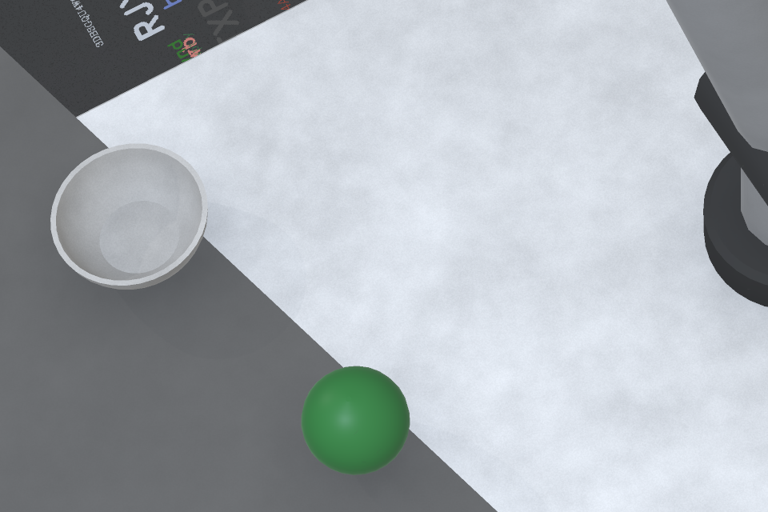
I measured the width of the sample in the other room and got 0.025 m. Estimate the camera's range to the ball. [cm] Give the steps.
Real size: about 5.5 cm
Opposite edges: (303, 435), (406, 405)
Size in pixels = sqrt((406 - 303)^2 + (435 - 405)^2) = 107 px
Focal length: about 2650 px
Distance = focal length * real size / size in pixels = 2650 * 5.5 / 107 = 136.2 cm
